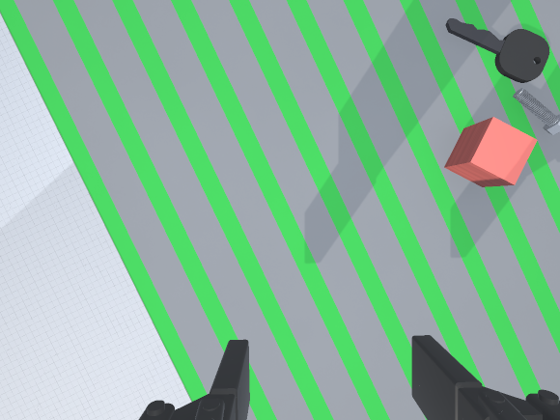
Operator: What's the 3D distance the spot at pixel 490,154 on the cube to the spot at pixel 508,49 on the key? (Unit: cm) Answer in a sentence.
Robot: A string stretched from the spot at pixel 490,154 on the cube to the spot at pixel 508,49 on the key would measure 6.6 cm.
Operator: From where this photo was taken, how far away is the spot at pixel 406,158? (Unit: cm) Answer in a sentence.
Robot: Seen from the camera, the spot at pixel 406,158 lies at a depth of 17.1 cm.
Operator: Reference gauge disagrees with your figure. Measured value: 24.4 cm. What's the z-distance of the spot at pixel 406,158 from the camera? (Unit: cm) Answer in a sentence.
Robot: The distance between the lens and the spot at pixel 406,158 is 24.4 cm.
